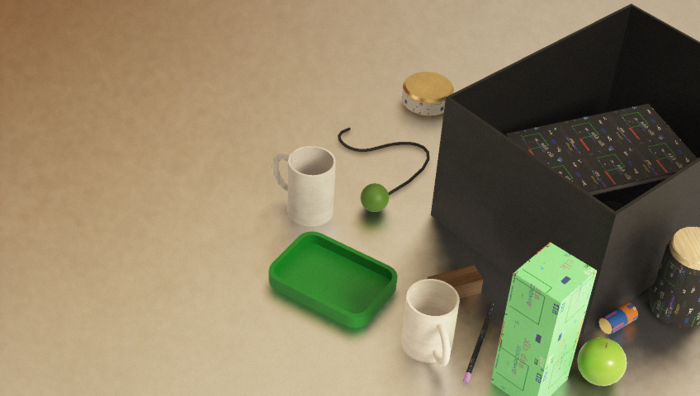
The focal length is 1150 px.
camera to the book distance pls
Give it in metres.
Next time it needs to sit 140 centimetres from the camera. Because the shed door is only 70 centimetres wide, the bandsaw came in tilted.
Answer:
1.65 m
